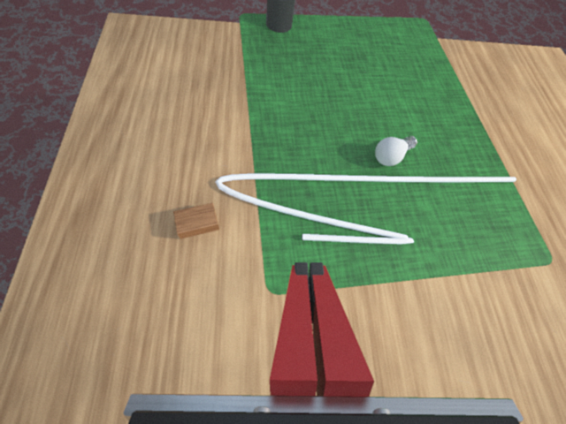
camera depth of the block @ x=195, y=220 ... 10 in
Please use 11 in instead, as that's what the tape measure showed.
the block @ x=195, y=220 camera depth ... 11 in
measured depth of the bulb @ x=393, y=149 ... 13 in
